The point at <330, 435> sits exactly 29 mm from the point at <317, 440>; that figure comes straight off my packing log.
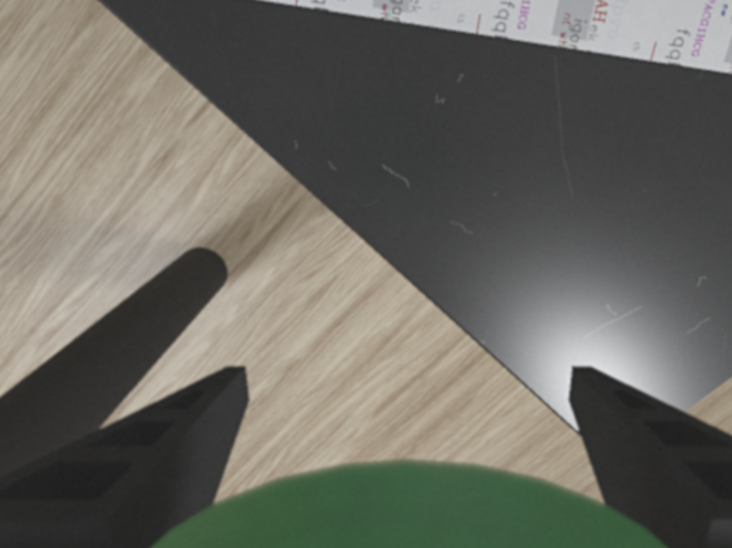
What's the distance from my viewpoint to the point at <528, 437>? Roughly 1014 mm.
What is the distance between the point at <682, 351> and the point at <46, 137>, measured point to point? Roughly 954 mm.
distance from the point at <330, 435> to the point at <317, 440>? 29 mm.
